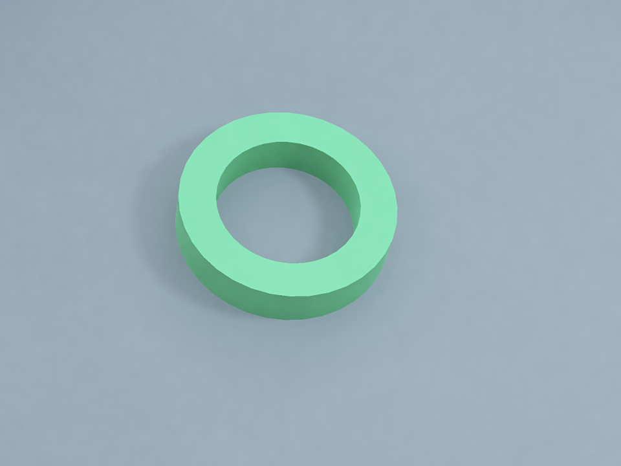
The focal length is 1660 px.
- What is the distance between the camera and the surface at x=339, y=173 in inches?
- Roughly 34.8 inches.
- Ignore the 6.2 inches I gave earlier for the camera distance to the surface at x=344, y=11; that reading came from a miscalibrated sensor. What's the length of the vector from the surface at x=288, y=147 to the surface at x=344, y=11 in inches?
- Roughly 4.8 inches.
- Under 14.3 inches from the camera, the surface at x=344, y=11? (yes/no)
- No.
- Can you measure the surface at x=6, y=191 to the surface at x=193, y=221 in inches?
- Roughly 4.1 inches.
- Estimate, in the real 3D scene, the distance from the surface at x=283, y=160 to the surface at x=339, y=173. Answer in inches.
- Roughly 1.3 inches.
